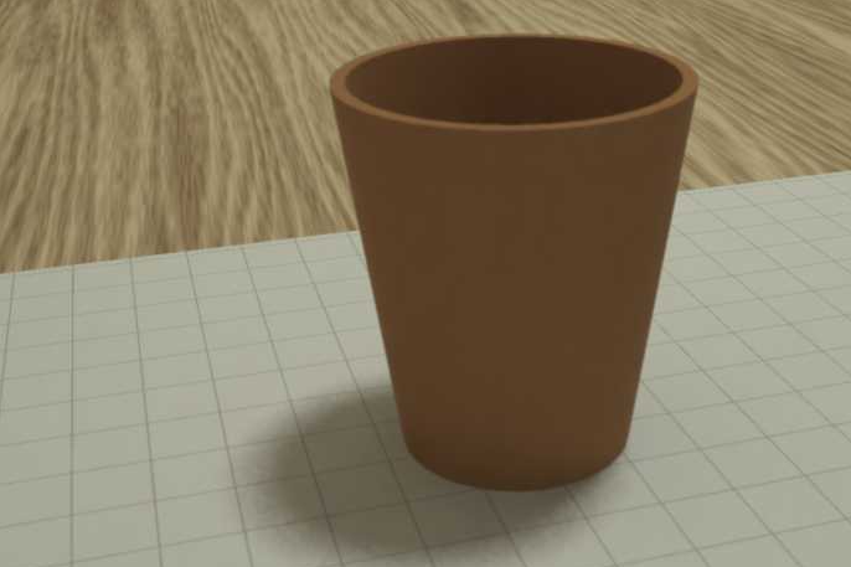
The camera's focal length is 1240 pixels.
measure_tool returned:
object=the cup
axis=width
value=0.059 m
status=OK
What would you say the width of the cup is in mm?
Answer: 59mm
